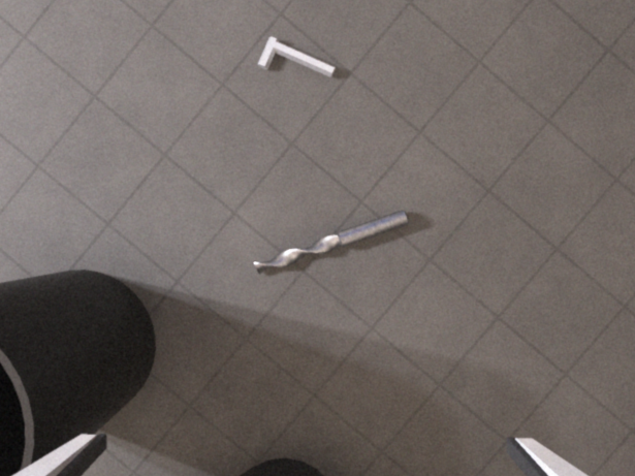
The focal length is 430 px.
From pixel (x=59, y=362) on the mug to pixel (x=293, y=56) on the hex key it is 193 millimeters.
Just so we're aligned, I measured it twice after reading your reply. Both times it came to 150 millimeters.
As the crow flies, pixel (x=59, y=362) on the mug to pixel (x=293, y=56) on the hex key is 150 millimeters.
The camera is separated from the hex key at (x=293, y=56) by 193 millimeters.
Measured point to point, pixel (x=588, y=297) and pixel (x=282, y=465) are 160 millimeters apart.
